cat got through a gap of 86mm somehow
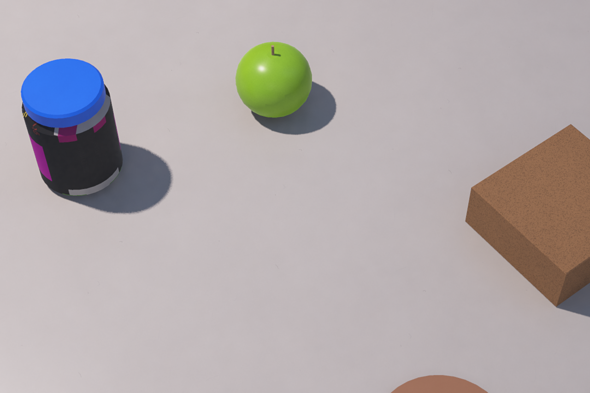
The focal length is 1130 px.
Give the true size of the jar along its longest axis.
117mm.
